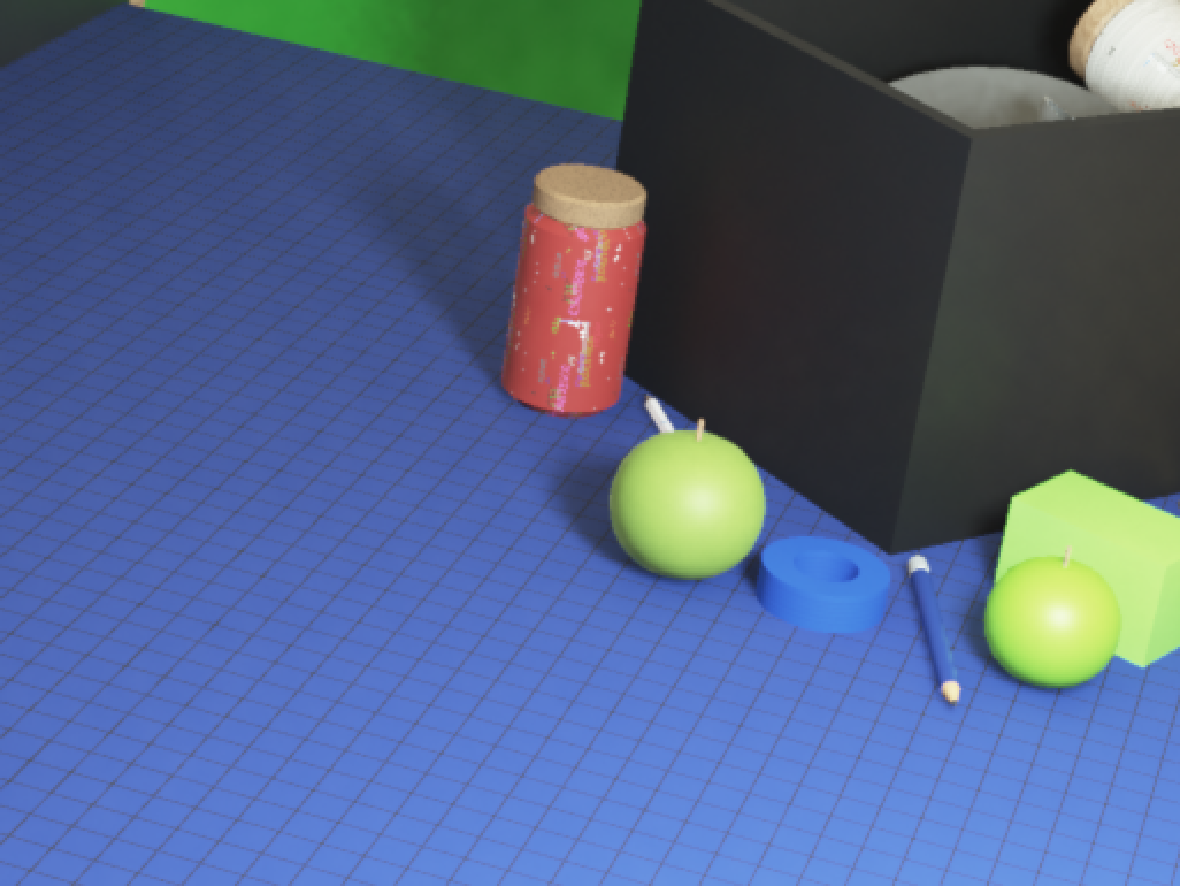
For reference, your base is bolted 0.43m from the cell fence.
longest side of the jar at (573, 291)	0.13m
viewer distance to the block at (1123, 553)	1.49m
